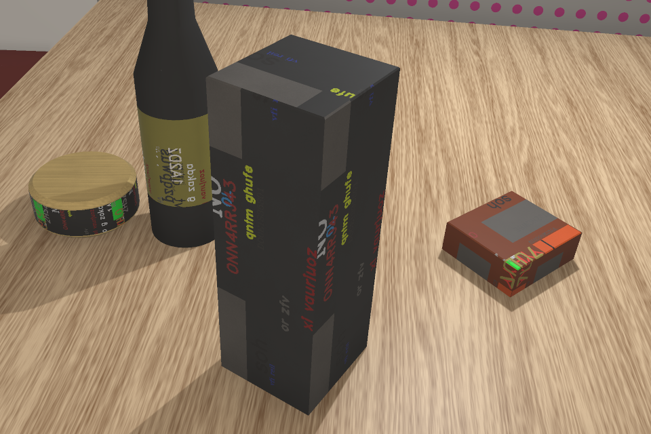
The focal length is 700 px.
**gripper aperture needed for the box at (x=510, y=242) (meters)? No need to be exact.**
About 0.08 meters across.

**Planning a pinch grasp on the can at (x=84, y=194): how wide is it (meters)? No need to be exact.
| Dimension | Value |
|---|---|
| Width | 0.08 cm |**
That 0.08 cm doesn't fit this picture. I'd estimate 0.08 meters.

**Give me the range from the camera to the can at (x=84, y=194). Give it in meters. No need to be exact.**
That's 0.56 meters.

